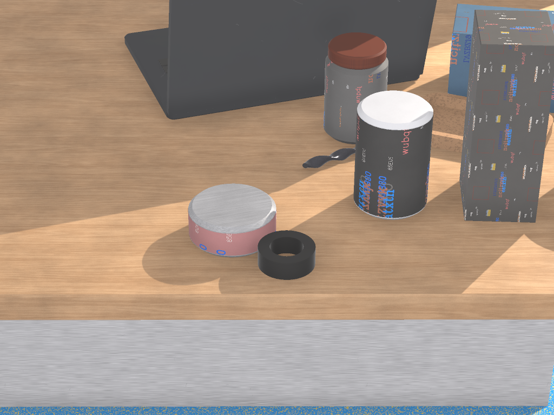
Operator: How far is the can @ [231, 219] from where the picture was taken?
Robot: Estimated at 1.31 meters.
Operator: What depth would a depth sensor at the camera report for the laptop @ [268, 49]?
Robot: Estimated at 1.51 meters.
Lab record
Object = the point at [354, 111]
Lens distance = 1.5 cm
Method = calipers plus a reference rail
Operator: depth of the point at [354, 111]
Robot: 1.5 cm can't be right. It looks like about 1.47 meters.
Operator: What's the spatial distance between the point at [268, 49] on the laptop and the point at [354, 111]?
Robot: Estimated: 0.12 meters.
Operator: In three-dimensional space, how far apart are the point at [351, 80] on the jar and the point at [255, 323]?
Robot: My estimate is 0.79 meters.
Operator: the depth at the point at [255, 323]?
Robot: That's 2.16 meters.
